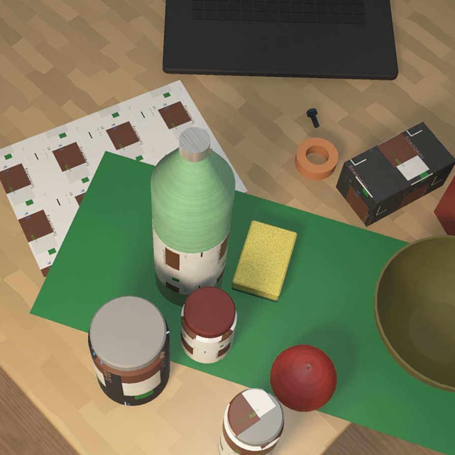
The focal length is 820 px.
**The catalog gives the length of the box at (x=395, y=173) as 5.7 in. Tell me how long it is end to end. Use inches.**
5.7 in

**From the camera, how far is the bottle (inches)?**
32.6 in

